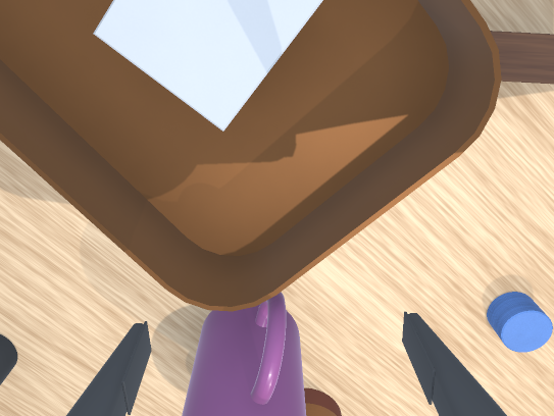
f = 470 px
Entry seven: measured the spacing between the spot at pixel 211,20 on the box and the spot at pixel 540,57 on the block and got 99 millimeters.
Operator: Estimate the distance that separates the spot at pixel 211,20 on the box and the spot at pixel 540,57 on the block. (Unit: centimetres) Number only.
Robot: 9.9
